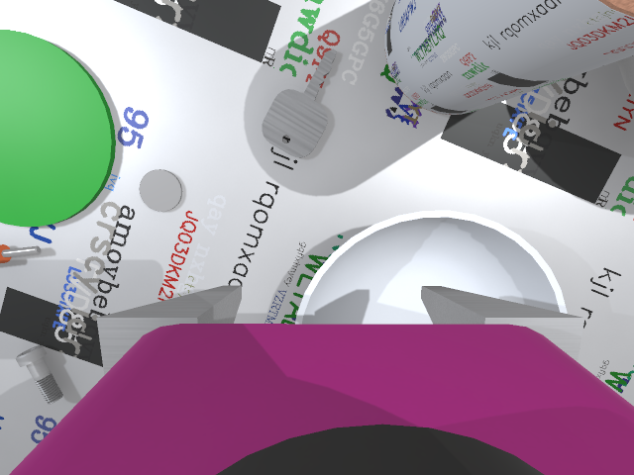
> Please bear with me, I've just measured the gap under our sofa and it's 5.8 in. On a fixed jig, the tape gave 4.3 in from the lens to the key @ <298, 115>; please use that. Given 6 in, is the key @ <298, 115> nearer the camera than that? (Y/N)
Y
